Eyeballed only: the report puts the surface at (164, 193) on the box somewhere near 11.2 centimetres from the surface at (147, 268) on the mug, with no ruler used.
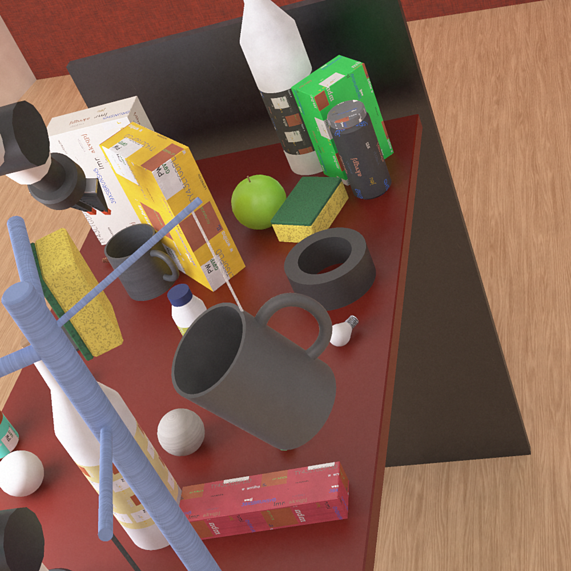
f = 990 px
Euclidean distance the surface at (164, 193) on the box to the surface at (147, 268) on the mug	15.7 centimetres
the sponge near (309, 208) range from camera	144.1 centimetres
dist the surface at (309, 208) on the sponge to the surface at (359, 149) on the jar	11 centimetres
